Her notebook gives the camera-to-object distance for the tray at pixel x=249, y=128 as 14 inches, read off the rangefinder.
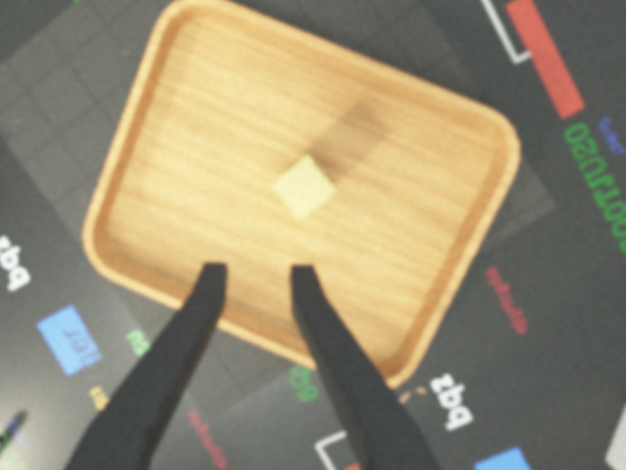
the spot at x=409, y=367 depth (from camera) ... 14.4 inches
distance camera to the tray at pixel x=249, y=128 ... 14 inches
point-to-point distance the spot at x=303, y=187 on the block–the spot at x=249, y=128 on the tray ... 2.8 inches
